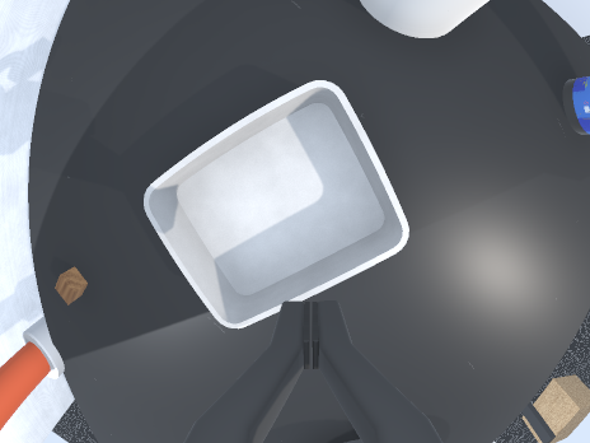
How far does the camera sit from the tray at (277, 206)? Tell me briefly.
The tray at (277, 206) sits about 19.3 cm away.
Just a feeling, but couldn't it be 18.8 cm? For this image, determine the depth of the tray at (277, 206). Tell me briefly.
Estimated at 19.3 cm.
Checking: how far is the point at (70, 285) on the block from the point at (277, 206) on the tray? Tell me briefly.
Looks like 22.7 cm.
